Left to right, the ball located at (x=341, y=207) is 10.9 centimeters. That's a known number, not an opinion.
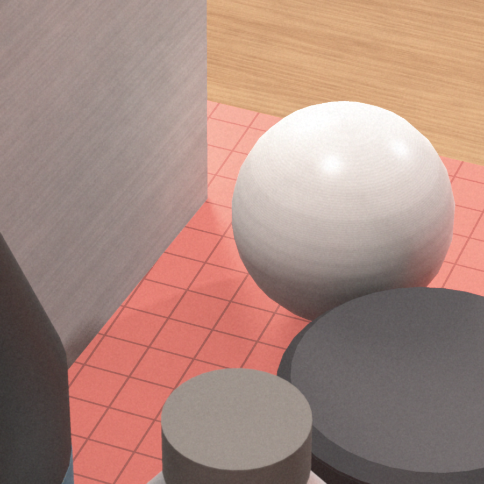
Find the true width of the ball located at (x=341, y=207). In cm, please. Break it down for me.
Real size ≈ 10.9 cm (from the question)
There's nothing to calculate: the width is 10.9 cm.
